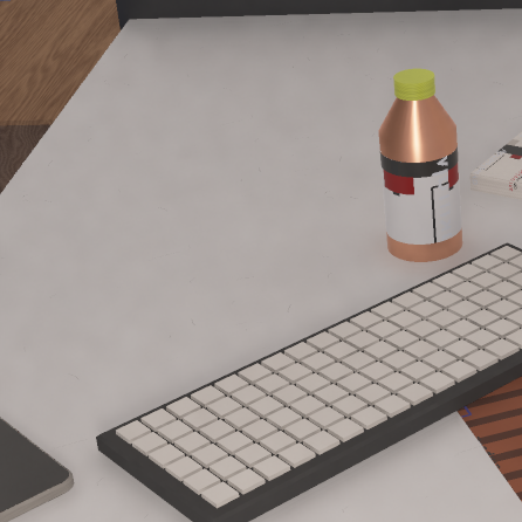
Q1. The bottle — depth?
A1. approx. 121.9cm

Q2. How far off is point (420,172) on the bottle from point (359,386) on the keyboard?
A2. approx. 21.2cm

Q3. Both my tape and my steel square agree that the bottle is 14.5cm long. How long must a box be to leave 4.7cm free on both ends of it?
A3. 23.9cm

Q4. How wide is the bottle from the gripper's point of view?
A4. approx. 5.6cm

